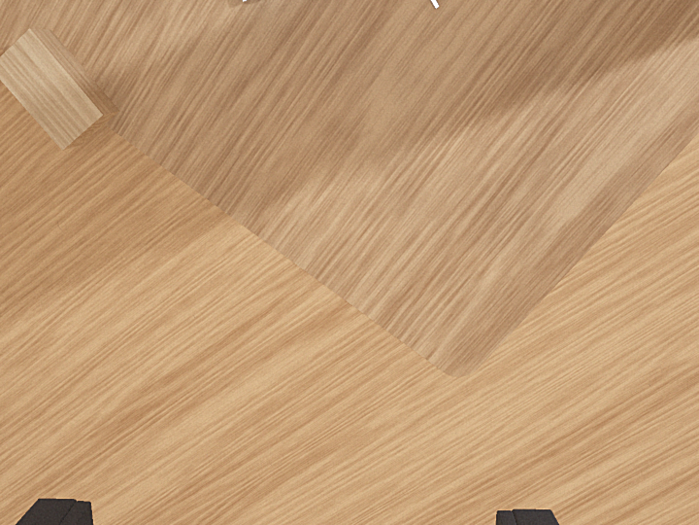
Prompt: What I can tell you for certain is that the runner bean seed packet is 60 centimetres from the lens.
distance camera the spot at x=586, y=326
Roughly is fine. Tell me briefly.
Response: Close to 35 centimetres.

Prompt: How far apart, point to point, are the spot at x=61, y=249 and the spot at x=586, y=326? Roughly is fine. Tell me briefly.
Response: Estimated: 28 centimetres.

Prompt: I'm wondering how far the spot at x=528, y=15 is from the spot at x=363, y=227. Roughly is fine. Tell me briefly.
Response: Around 13 centimetres, point to point.

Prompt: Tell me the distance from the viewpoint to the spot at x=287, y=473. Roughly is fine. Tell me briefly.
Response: Roughly 39 centimetres.

